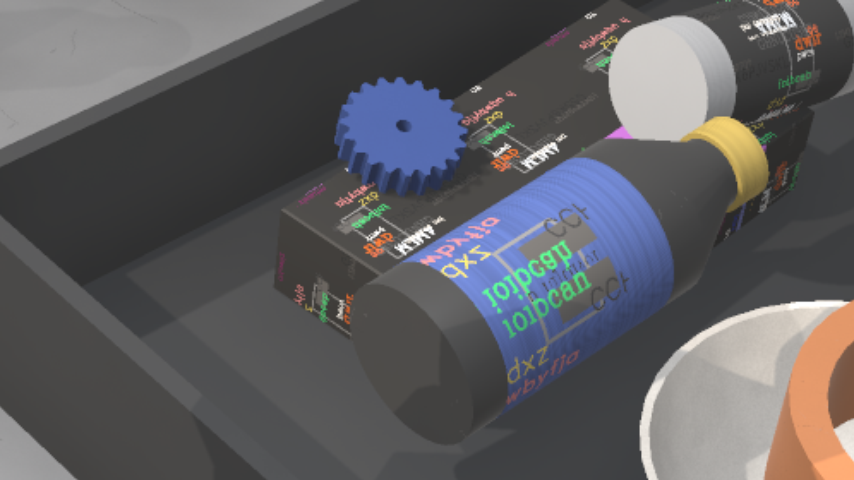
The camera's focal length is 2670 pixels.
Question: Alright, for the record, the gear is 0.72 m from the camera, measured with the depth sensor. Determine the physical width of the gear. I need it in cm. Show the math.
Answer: Depth ≈ 72.0 cm, as given
Endpoints: (338, 124), (463, 149)
Apparent span = sqrt((463 - 338)^2 + (149 - 124)^2) = 127 px
Actual span = depth * apparent span / focal length = 72.0 * 127 / 2670 = 3.4 cm
